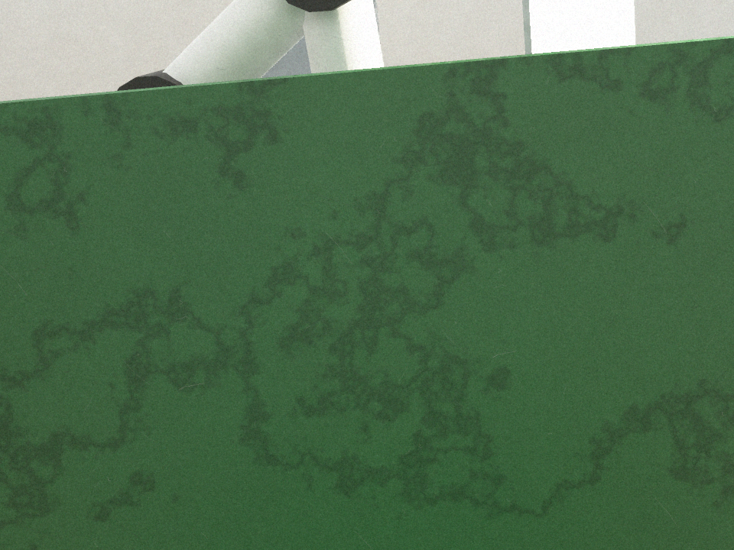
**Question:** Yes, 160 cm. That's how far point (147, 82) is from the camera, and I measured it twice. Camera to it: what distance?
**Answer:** 160 cm.

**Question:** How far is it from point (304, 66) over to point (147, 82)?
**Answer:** 34.5 cm.

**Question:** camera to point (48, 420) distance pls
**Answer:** 121.7 cm.

